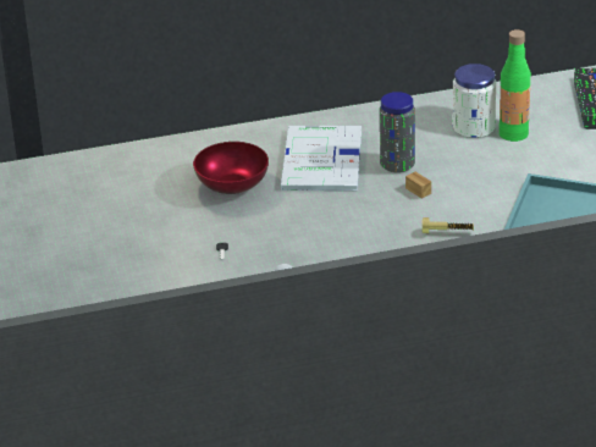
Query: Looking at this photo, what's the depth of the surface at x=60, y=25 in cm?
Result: 620 centimetres
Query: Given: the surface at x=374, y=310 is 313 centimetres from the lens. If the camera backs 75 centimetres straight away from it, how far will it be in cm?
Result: 388 centimetres
